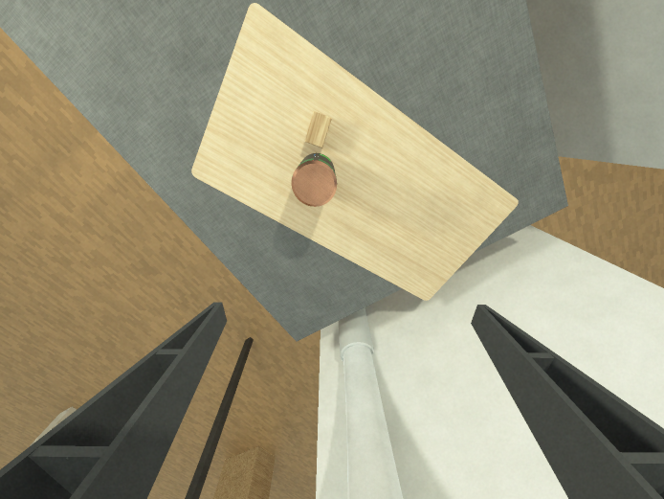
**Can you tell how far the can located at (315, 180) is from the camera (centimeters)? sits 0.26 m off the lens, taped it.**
26 cm

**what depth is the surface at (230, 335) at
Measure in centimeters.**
120.1 cm

